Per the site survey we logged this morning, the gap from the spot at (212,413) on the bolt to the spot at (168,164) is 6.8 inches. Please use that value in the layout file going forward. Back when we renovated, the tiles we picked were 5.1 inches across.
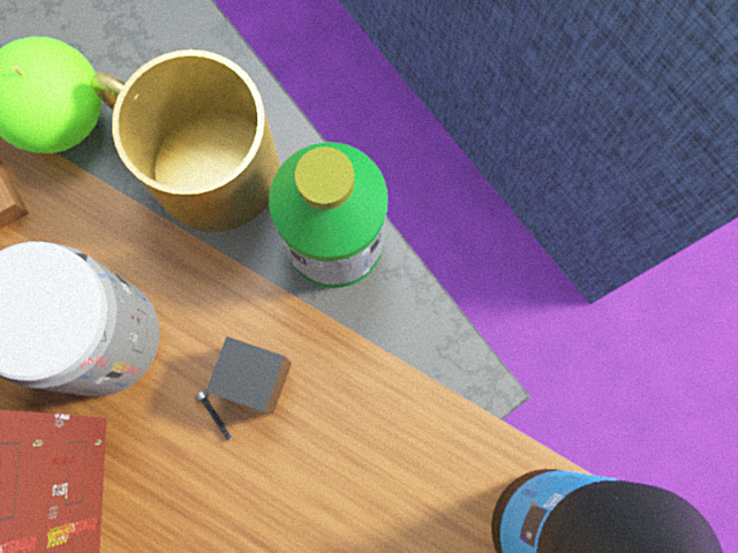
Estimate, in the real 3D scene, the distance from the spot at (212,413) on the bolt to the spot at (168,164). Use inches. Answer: 6.8 inches.
